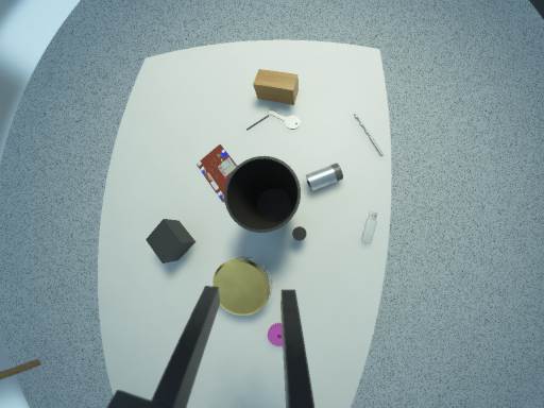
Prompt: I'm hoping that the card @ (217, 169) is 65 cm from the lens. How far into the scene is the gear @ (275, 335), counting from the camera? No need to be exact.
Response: 31 cm

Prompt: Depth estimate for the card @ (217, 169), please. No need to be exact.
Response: 36 cm

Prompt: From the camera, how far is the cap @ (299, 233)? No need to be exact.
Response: 31 cm

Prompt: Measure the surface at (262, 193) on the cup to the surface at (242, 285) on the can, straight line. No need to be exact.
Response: 14 cm

